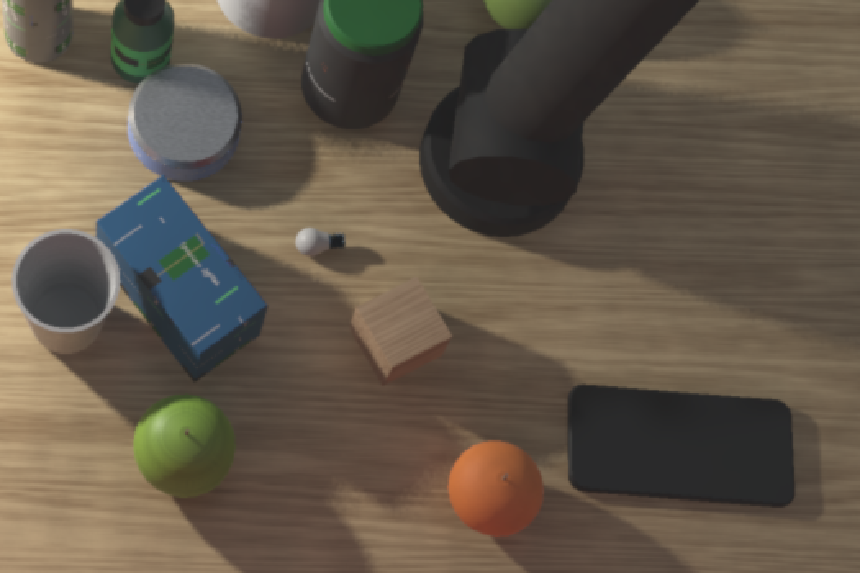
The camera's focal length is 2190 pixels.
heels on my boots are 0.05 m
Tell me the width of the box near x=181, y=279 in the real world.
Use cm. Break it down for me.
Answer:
Distance from the camera ≈ 155.9 cm
Opposite edges: (137, 309), (219, 246)
Size in pixels = √((219 − 137)² + (309 − 246)²) = 103 px
Real size = distance from the camera × size in pixels ÷ focal length = 155.9 × 103 ÷ 2190 = 7.3 cm
